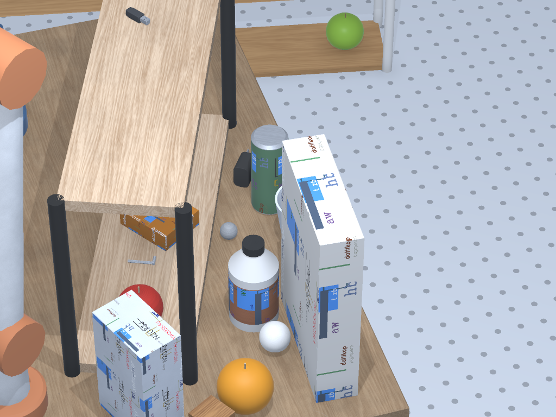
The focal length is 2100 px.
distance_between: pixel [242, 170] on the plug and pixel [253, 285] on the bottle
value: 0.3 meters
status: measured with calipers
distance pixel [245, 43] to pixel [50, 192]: 1.49 meters
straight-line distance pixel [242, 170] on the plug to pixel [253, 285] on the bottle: 0.3 meters
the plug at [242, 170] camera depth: 3.11 meters
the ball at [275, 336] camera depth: 2.86 meters
